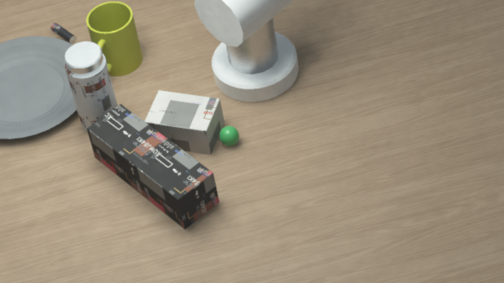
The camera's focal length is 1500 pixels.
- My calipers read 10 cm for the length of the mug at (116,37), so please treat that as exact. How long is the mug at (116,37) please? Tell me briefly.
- 10 cm.
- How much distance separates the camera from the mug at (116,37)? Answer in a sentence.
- It's 197 cm away.
